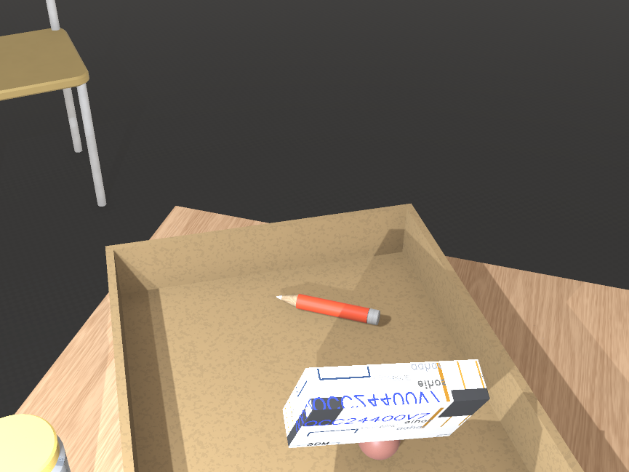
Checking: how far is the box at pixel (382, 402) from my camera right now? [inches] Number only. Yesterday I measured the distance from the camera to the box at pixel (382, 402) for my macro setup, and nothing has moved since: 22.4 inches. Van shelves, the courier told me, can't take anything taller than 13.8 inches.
22.4
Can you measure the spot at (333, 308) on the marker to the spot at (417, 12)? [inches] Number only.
104.8
